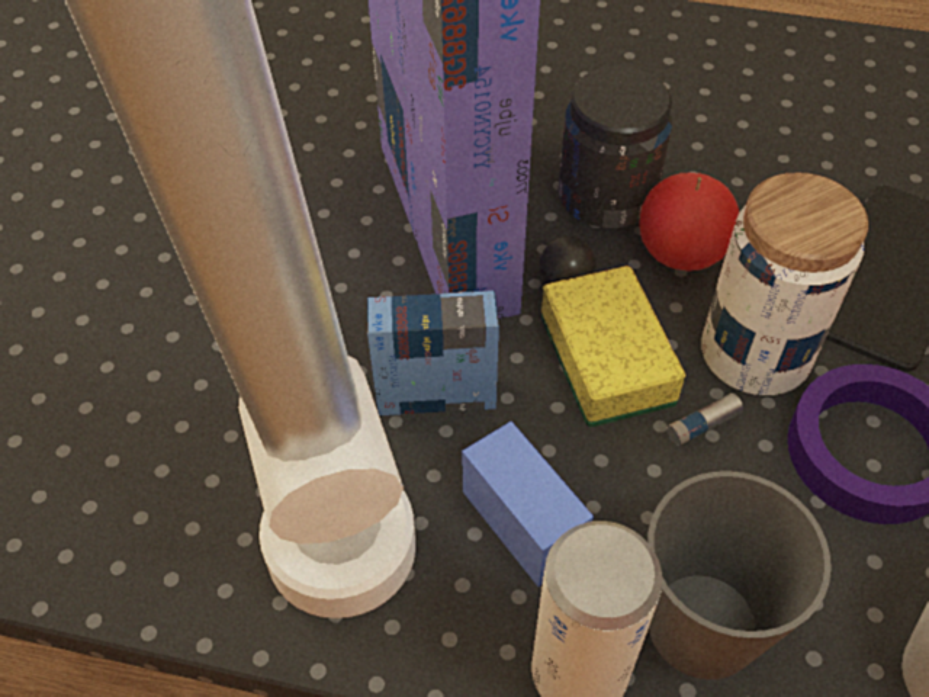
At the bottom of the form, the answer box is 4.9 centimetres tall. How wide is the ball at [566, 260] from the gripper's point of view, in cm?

Somewhere near 3.8 centimetres.

